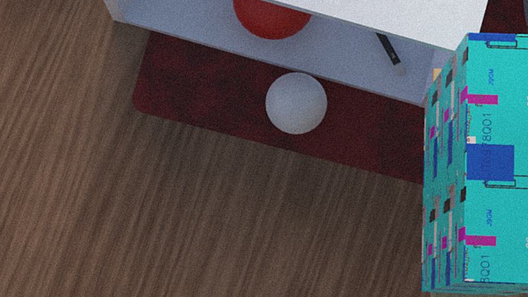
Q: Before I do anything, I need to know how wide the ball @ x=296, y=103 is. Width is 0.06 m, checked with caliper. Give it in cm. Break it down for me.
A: Real size ≈ 6.0 cm (as stated)
No estimate is needed, so the answer is 6.0 cm.
